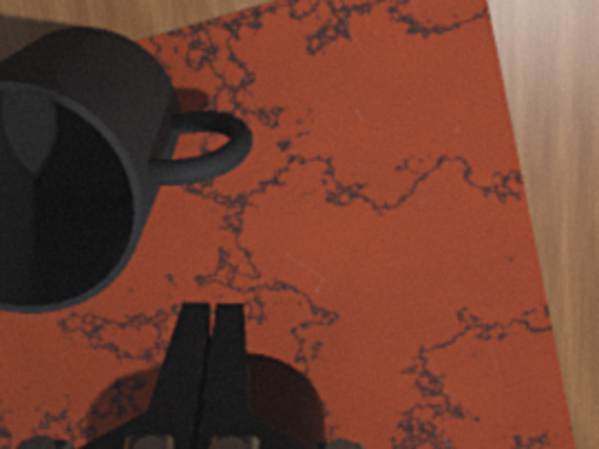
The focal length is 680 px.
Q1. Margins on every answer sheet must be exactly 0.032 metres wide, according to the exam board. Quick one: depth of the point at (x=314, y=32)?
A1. 0.303 metres.

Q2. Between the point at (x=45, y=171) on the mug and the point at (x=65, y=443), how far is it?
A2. 0.25 metres.

